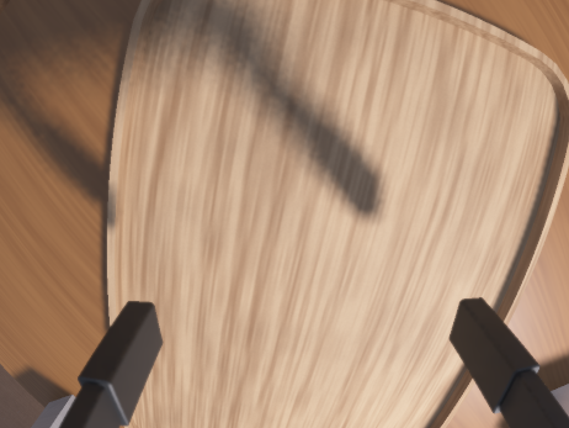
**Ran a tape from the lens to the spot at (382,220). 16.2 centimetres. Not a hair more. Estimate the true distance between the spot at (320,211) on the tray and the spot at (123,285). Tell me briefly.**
Straight line: 11.8 centimetres.

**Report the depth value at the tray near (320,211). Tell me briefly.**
The camera is 16.2 centimetres from the tray near (320,211).

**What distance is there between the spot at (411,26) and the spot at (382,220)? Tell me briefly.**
I get 9.6 centimetres.

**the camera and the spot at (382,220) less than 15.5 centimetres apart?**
no

